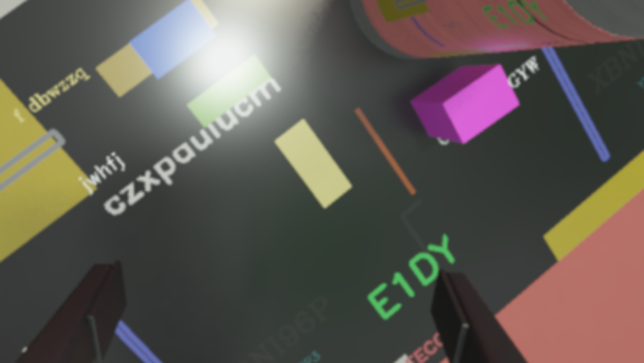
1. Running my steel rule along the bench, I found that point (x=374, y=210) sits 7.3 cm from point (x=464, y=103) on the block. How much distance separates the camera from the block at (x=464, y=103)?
approx. 23.7 cm
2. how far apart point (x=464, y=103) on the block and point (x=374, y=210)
7.3 cm
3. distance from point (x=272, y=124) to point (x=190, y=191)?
approx. 5.2 cm
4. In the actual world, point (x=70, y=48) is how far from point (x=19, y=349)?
approx. 14.3 cm
